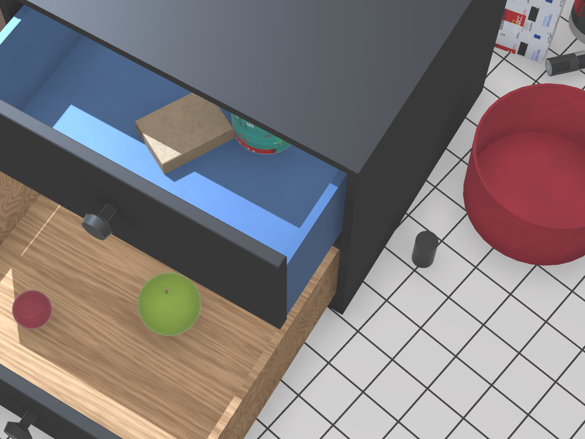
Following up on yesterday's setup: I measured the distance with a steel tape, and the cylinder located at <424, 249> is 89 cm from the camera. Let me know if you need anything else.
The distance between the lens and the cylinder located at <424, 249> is 89 cm.
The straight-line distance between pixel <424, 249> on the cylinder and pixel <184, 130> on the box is 21 cm.
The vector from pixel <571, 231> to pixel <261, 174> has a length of 23 cm.
